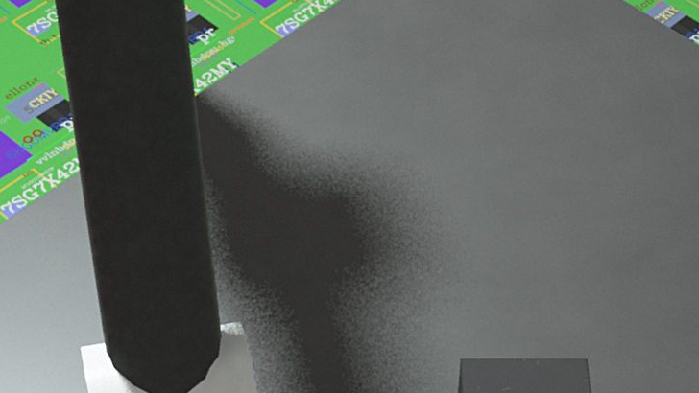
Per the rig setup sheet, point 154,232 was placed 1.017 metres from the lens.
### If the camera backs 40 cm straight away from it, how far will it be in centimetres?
141.7 cm

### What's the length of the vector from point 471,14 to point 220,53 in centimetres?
138.4 cm

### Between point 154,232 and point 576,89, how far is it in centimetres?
57.3 cm

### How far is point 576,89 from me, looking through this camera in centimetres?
150.9 cm

